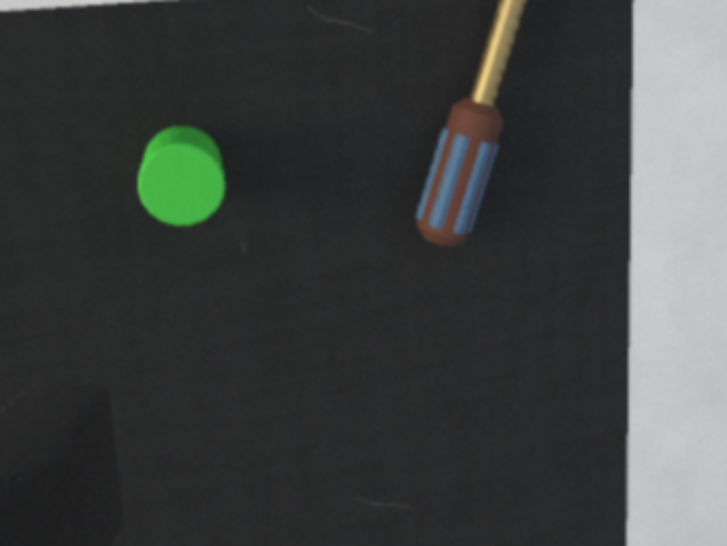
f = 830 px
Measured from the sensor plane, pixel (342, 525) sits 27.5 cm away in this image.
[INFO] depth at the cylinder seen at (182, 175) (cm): 20
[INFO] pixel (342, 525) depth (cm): 27.5
